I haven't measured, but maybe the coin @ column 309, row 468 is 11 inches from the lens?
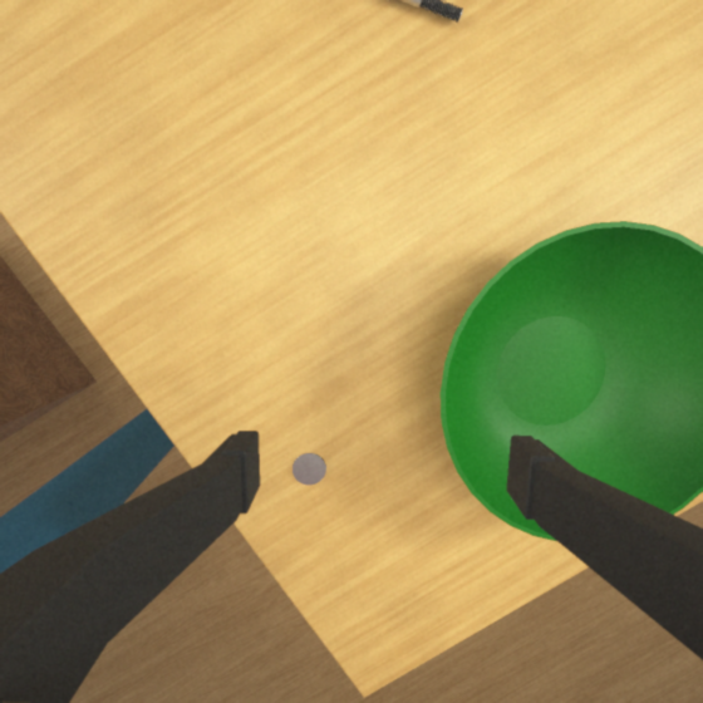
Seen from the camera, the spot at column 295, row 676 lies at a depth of 56 inches.
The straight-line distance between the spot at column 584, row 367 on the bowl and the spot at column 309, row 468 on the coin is 8 inches.
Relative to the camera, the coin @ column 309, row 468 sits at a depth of 12 inches.
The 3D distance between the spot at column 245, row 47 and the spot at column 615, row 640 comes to 79 inches.
